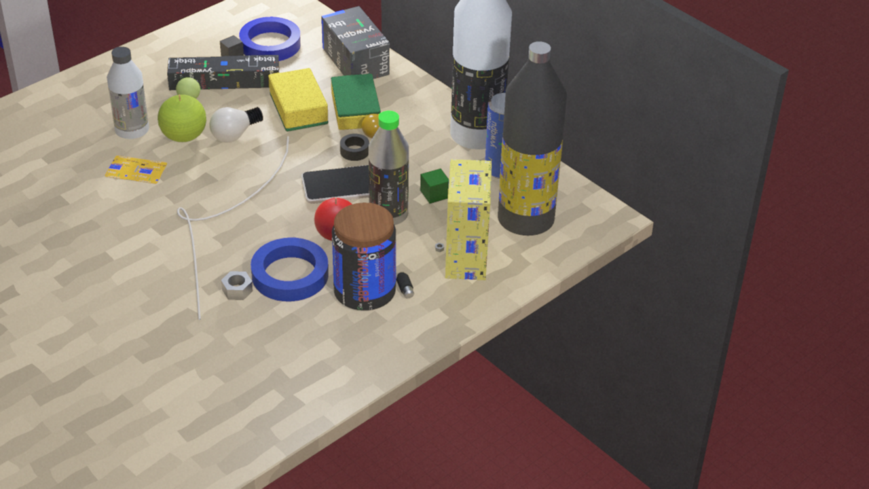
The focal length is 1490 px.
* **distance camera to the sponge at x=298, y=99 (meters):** 2.43
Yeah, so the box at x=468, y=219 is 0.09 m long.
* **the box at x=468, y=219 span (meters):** 0.09
